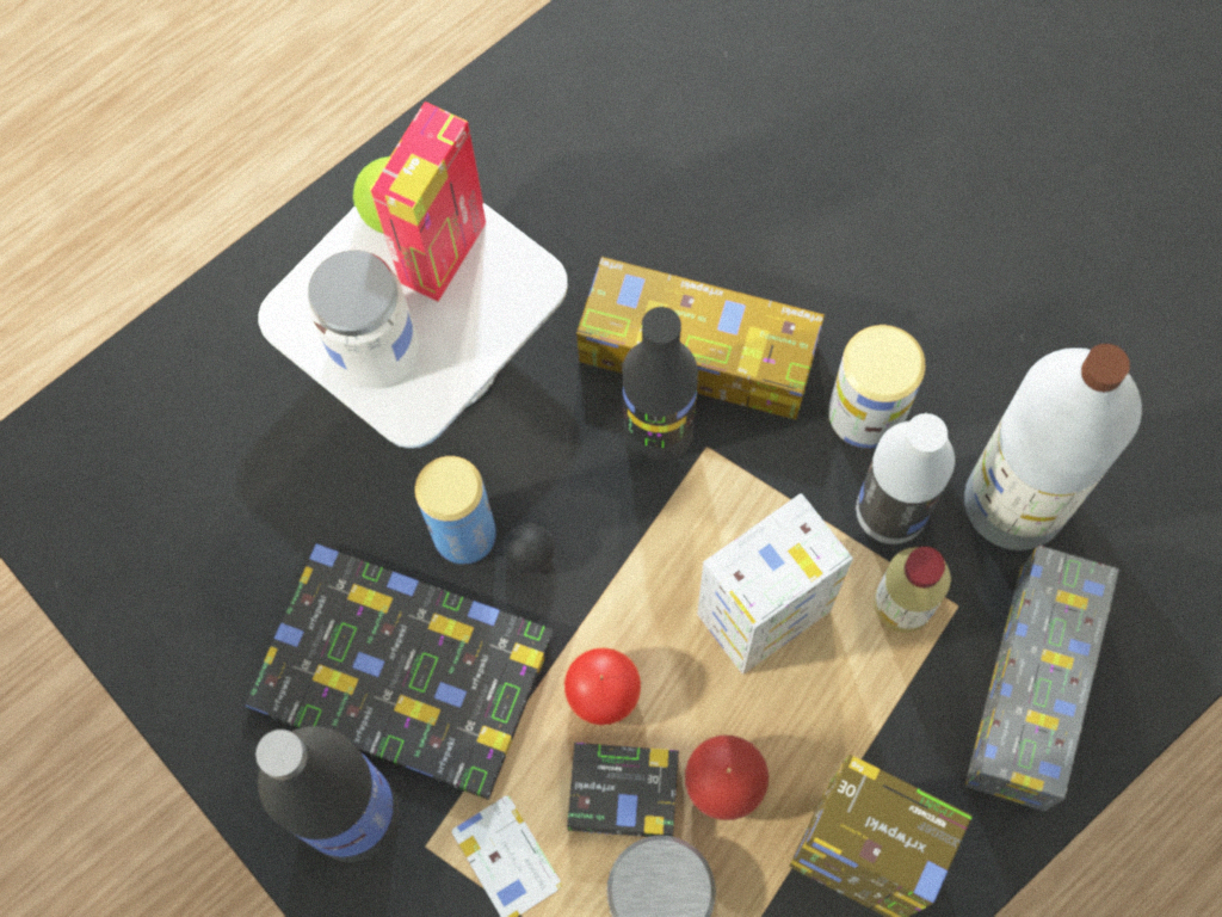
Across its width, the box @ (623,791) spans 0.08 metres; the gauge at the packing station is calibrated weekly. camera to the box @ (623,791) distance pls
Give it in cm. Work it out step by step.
True size = 8.0 cm (from the question)
Endpoints: (571, 786), (674, 794)
Size in pixels = sqrt((674 - 571)^2 + (794 - 786)^2) = 103 px
Focal length ≈ 1740 px
Distance = focal length * true size / size in pixels = 1740 * 8.0 / 103 = 135.1 cm
